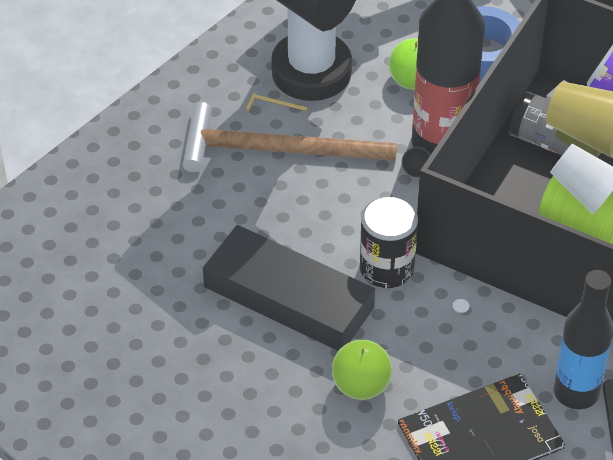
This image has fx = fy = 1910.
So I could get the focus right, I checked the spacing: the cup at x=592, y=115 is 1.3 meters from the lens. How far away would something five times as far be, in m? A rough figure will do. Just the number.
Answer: 6.5
